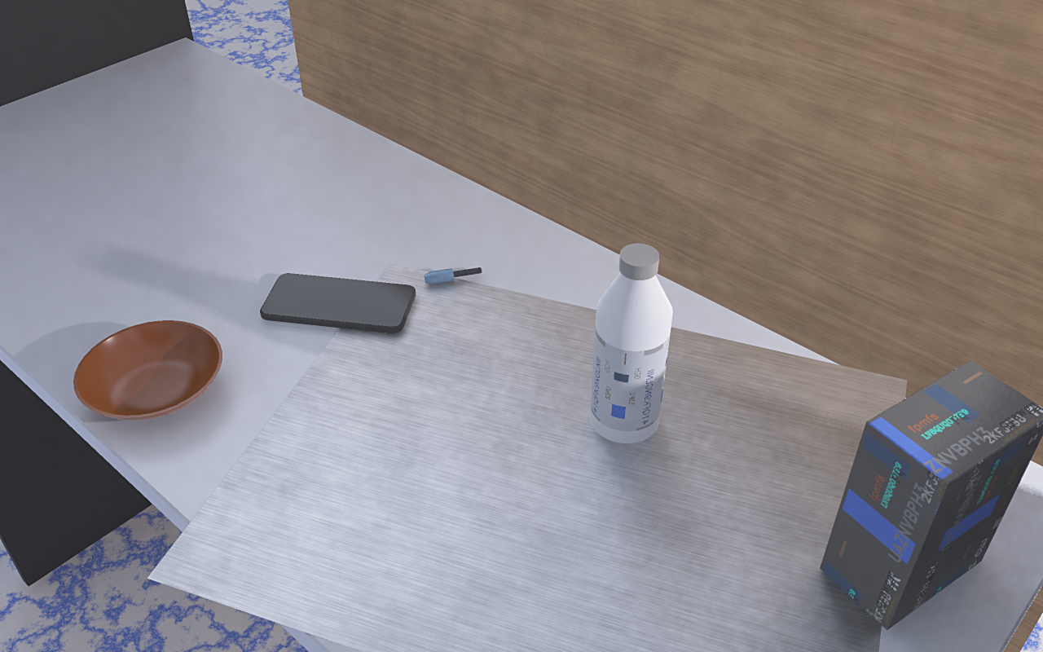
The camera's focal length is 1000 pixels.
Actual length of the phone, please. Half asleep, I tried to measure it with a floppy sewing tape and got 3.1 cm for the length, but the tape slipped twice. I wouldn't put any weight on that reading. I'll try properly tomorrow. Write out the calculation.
Depth ≈ 98.5 cm
Edge pixels: (268, 295), (410, 310)
Size in pixels = √((410 - 268)² + (310 - 295)²) = 143 px
True size = depth × size in pixels / focal length = 98.5 × 143 / 1000 = 14.1 cm
